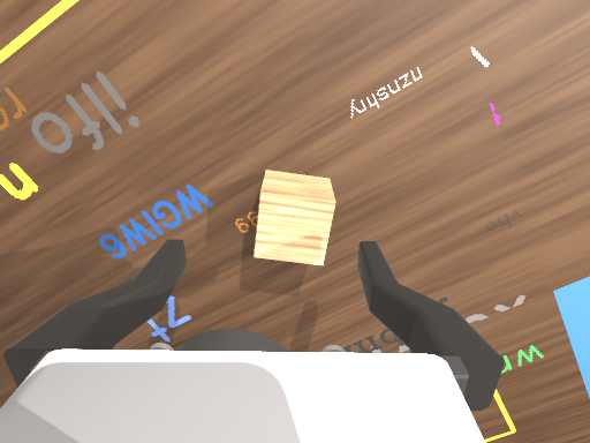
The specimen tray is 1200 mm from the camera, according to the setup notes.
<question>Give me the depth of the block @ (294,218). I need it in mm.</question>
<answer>148</answer>
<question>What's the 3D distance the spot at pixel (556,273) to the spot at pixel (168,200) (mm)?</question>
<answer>209</answer>
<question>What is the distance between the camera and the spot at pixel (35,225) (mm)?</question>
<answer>184</answer>
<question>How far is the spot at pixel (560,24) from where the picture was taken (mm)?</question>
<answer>145</answer>
